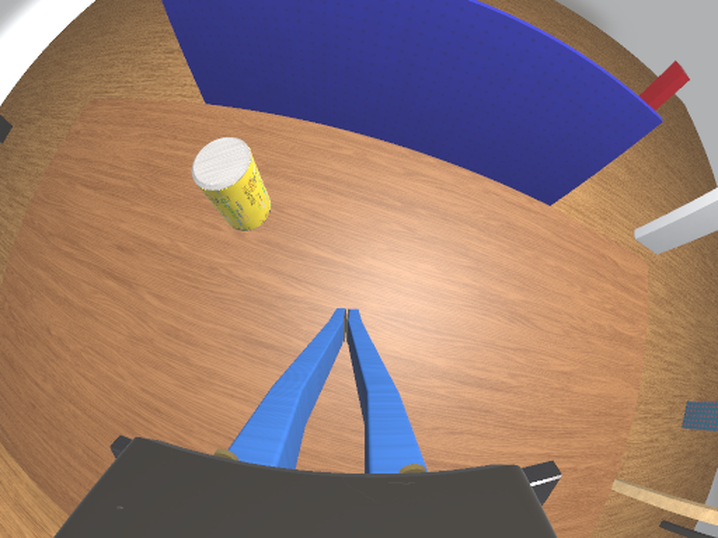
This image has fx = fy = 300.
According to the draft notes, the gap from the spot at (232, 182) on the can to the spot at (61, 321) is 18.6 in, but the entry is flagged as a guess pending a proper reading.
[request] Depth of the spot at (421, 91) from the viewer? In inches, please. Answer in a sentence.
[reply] It's about 26.4 in away.
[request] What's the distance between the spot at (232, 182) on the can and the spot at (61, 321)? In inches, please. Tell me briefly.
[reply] Around 16.1 in.
